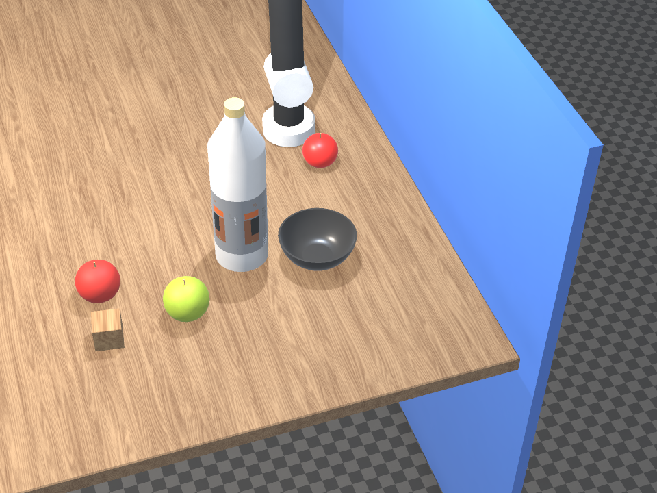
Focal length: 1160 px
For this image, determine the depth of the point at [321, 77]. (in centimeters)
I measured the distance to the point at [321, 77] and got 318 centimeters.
318 centimeters

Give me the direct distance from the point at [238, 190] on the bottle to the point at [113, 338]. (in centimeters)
roughly 41 centimeters

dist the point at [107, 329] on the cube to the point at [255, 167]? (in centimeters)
roughly 46 centimeters

